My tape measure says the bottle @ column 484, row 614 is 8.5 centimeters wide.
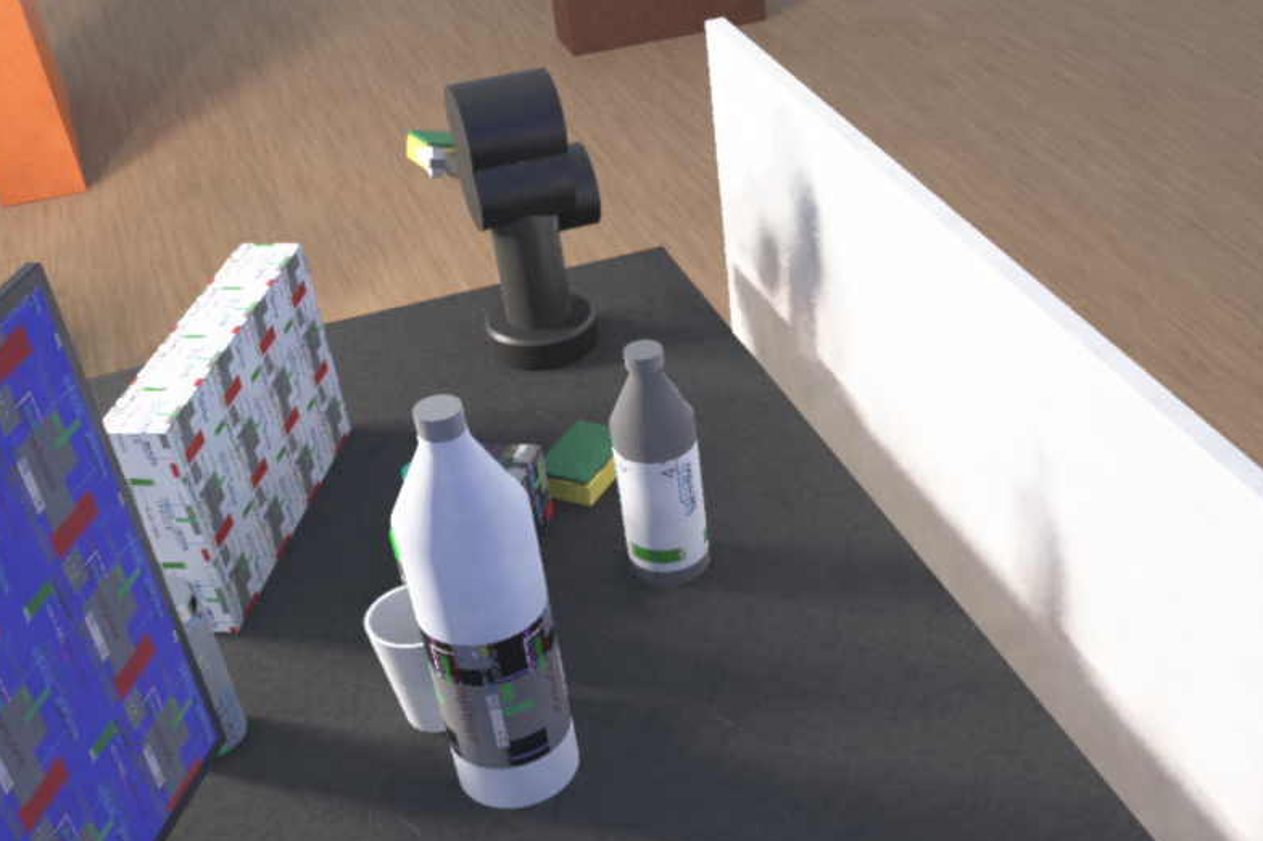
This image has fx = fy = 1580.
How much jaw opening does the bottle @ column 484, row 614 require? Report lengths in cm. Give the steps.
Real size = 8.5 cm (given)
No estimate is needed, so the answer is 8.5 cm.
